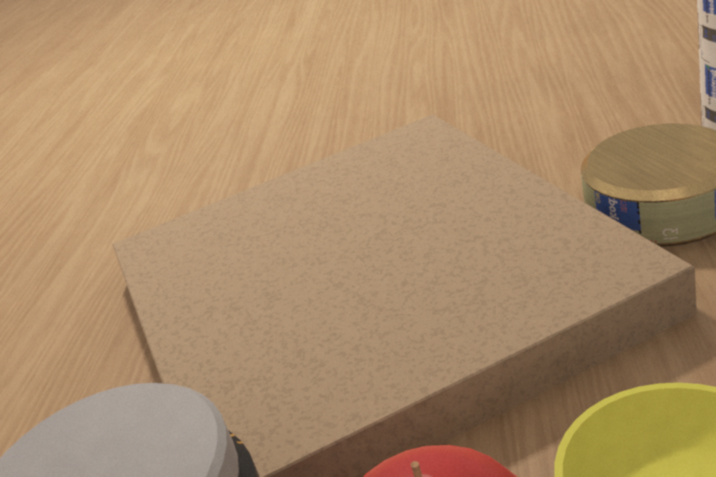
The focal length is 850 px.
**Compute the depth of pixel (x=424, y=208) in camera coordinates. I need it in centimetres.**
approximately 48.9 centimeters

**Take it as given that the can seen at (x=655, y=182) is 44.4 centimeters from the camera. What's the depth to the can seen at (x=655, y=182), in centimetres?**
44.4 centimeters

